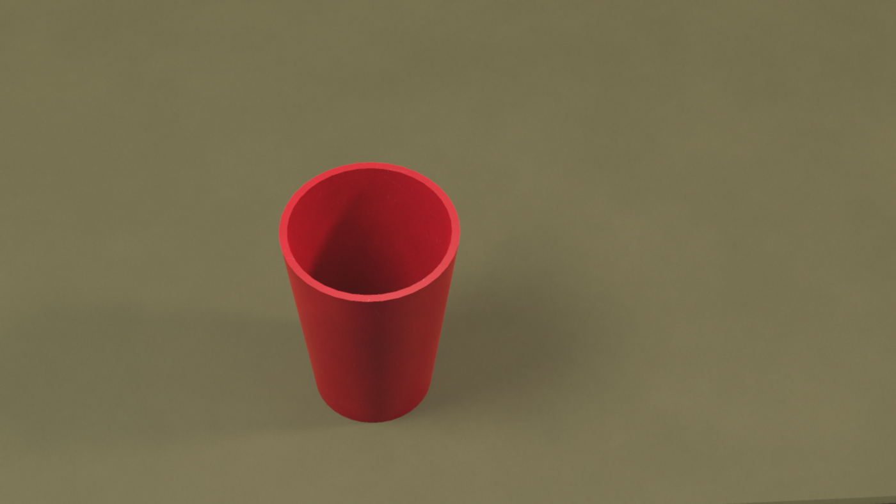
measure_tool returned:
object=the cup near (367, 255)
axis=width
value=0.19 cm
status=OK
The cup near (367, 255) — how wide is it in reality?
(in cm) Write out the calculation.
0.19 cm can't be right, so I'll go by the picture.
Depth ≈ 77.0 cm
Edges: (288, 275), (446, 307)
Span in pixels = √((446 − 288)² + (307 − 275)²) = 161 px
Focal length ≈ 2040 px
Physical span = depth × span in pixels ÷ focal length = 77.0 × 161 ÷ 2040 = 6.1 cm
